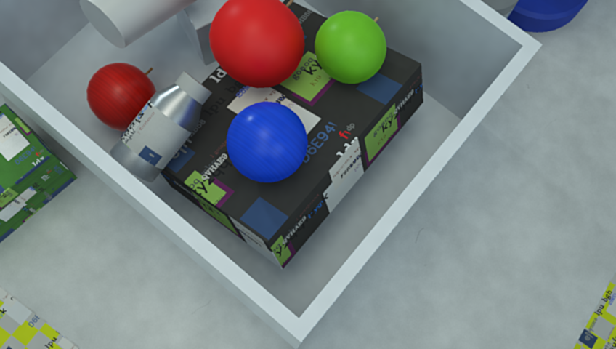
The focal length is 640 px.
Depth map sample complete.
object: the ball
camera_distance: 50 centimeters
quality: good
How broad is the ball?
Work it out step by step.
Distance from the camera = 50.0 cm (as stated)
Edges: (227, 141), (306, 141)
Size in pixels = 306 − 227 = 79 px
Physical size = distance from the camera × size in pixels / focal length = 50.0 × 79 / 640 = 6.2 cm
